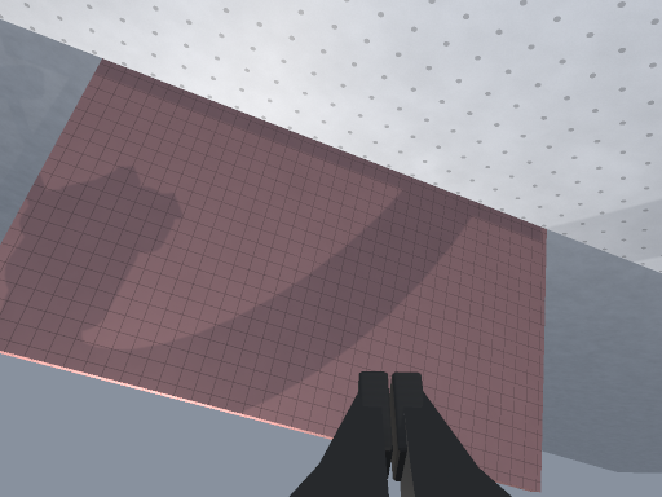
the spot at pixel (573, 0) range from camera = 27.1 cm
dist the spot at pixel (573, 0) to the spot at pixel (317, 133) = 19.7 cm
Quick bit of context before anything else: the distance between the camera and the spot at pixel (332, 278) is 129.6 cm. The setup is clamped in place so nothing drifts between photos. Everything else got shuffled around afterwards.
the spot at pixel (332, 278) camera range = 129.6 cm
